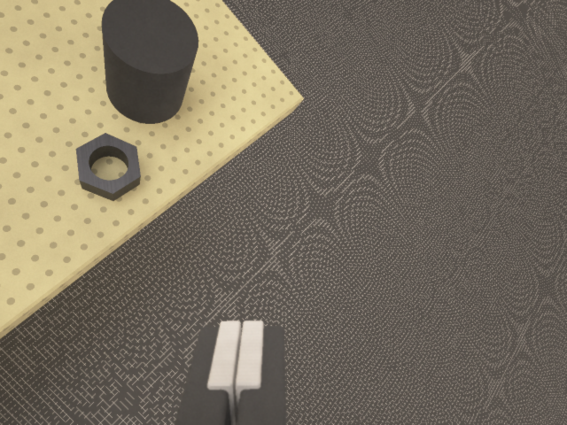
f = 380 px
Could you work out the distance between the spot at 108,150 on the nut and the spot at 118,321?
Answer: 0.722 meters.
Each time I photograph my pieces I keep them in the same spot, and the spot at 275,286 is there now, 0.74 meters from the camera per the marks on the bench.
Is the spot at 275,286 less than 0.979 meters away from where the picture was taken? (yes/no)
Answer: Yes.
